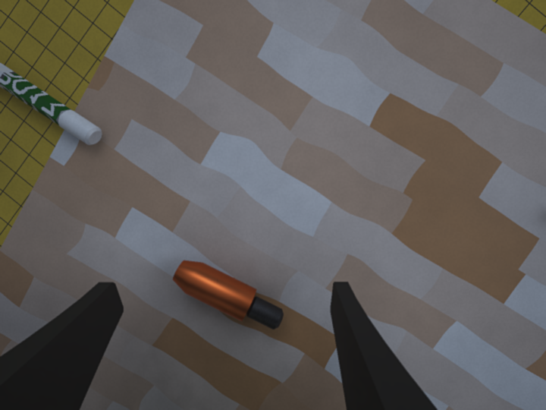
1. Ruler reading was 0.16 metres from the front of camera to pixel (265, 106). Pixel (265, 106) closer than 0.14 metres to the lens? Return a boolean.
False
